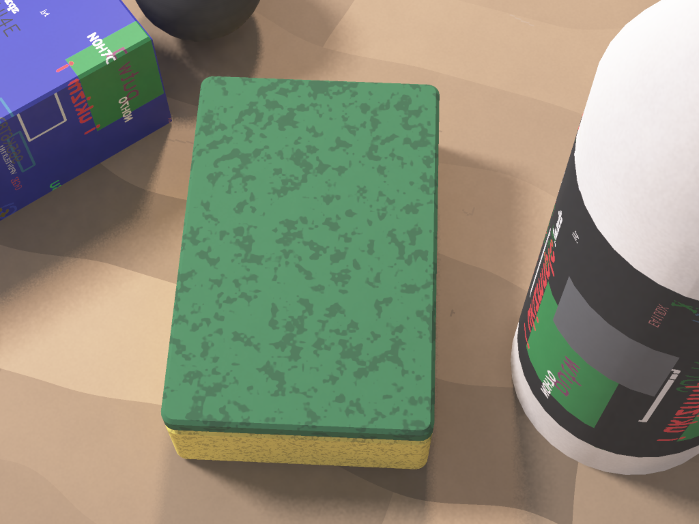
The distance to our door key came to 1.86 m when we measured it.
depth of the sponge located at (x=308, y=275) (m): 0.3
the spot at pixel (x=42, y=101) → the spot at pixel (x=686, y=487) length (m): 0.19
